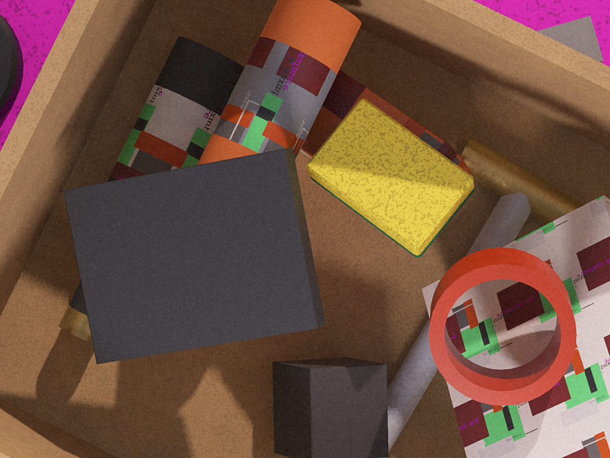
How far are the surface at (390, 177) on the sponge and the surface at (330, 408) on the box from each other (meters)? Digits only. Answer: 0.174
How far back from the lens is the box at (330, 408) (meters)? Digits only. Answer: 1.19
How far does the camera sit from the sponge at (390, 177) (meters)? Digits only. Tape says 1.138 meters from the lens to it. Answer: 1.138
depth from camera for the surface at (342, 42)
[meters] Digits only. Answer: 1.155
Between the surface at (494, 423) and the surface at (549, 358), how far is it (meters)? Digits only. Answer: 0.072
